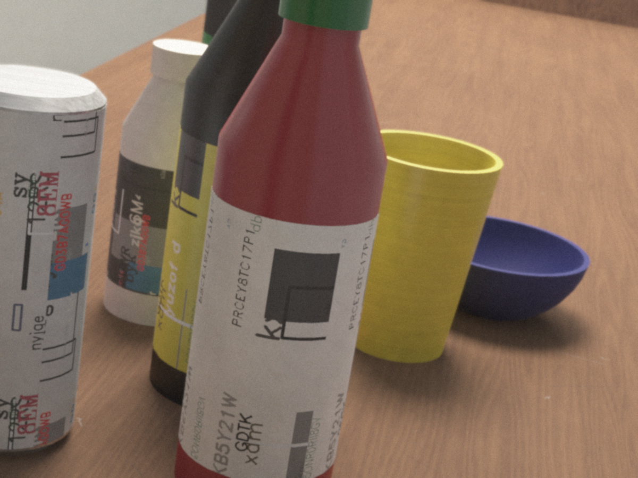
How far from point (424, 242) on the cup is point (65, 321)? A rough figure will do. roughly 7 inches
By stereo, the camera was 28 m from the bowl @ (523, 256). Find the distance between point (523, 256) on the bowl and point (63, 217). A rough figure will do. roughly 14 inches
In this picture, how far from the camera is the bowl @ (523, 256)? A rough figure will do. That 28 m doesn't fit this picture. I'd estimate 28 inches.
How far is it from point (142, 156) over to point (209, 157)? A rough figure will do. roughly 4 inches
